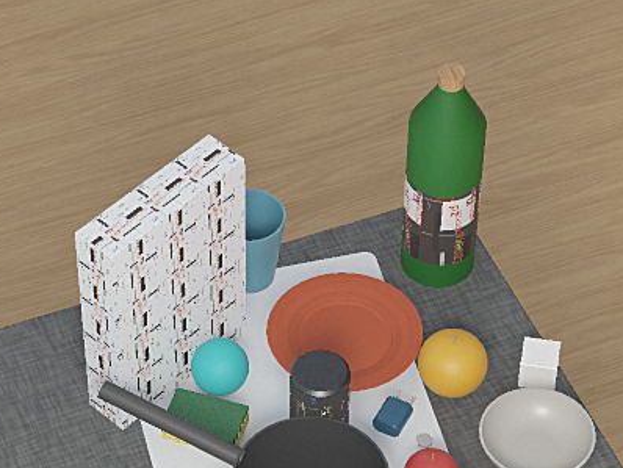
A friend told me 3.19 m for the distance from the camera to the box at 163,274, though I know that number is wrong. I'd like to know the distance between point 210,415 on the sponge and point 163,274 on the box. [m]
0.19
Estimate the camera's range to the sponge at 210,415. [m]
2.75
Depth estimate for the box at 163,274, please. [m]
2.65
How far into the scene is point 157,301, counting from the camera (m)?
2.67
